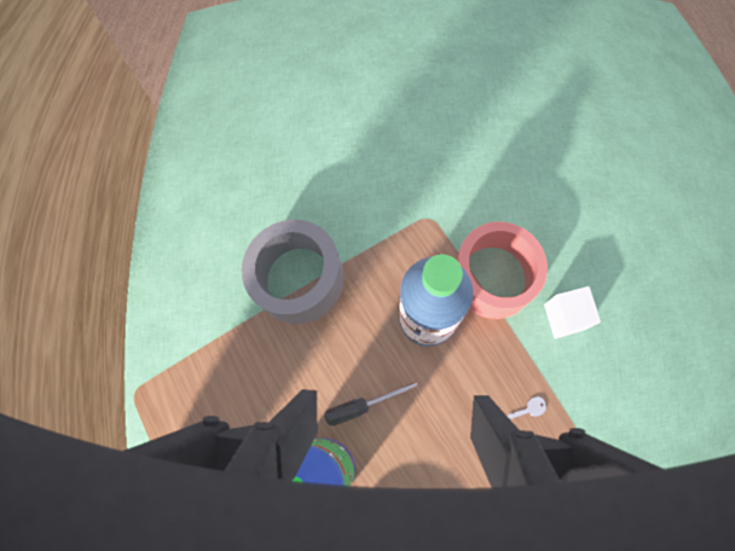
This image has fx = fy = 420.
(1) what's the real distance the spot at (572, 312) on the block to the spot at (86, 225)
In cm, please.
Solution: 79.9
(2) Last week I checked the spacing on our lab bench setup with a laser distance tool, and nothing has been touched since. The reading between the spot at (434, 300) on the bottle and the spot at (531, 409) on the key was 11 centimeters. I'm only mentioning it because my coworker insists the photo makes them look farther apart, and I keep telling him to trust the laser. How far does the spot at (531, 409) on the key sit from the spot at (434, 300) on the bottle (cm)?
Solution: 11
